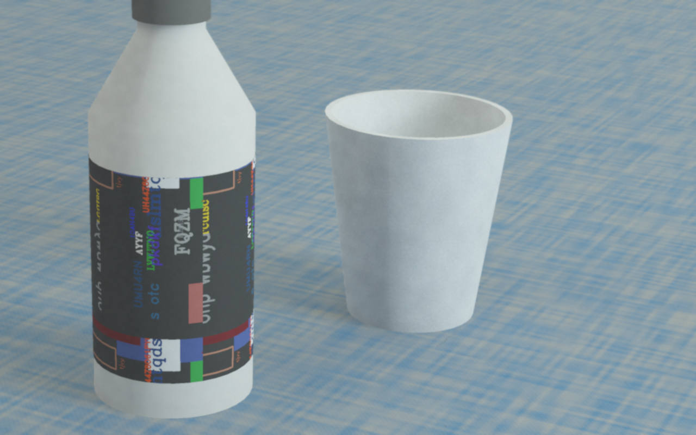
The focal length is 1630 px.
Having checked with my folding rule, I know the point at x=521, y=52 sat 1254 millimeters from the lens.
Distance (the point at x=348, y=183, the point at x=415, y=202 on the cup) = 33 millimeters
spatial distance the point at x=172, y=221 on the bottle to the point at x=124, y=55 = 66 millimeters
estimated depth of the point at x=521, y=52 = 1254 millimeters
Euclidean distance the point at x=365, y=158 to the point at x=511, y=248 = 163 millimeters
